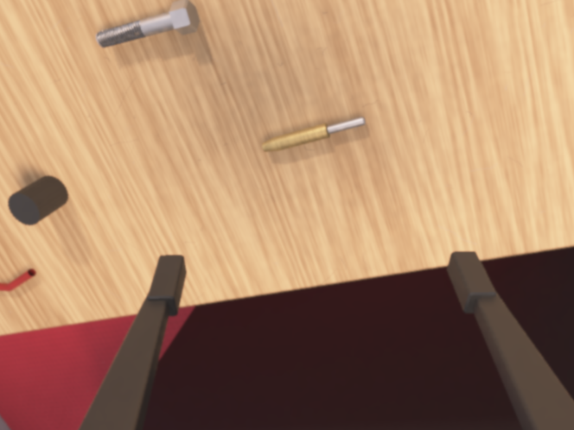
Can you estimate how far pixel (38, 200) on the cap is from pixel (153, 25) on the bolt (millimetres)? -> 120
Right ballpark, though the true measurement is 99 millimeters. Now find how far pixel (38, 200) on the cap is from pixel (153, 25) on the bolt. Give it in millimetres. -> 99
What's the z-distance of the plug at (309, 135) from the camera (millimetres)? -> 190
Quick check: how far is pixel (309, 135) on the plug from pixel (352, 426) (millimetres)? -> 395
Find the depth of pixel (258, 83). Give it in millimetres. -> 192
